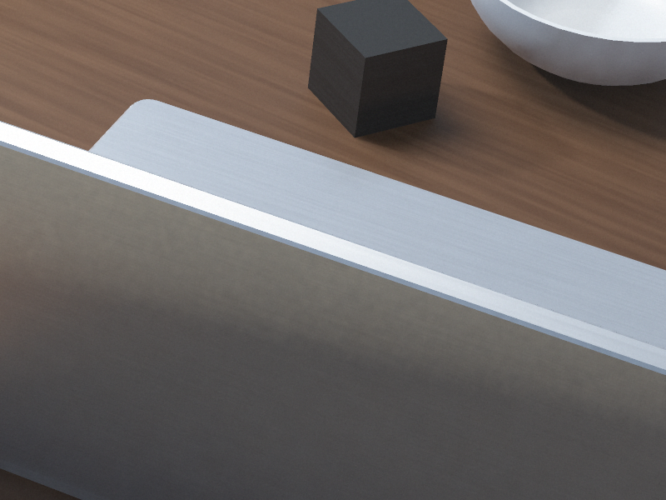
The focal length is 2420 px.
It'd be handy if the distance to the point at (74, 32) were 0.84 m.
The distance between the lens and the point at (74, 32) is 1.152 m.
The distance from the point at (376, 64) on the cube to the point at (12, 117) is 0.166 m.
